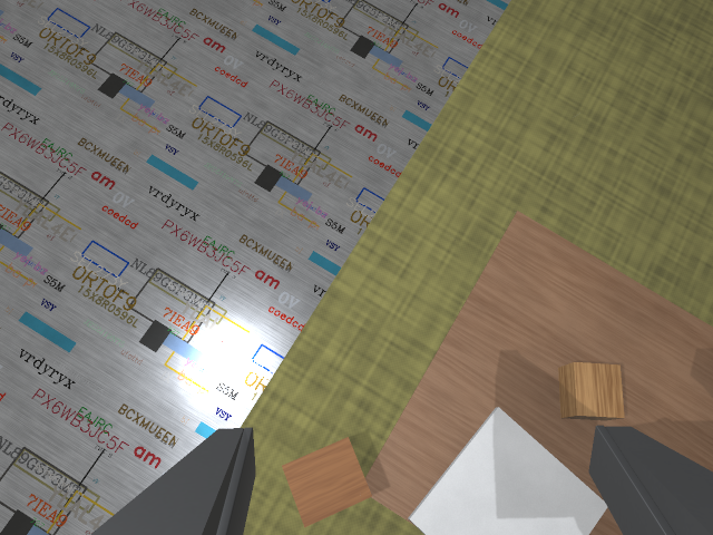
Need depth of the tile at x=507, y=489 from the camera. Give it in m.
0.434
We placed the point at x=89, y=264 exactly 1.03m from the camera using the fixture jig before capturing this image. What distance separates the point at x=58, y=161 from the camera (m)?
1.077
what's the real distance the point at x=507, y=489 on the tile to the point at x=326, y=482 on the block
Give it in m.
0.131
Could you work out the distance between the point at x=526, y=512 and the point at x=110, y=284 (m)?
0.807
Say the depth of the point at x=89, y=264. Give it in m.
1.03
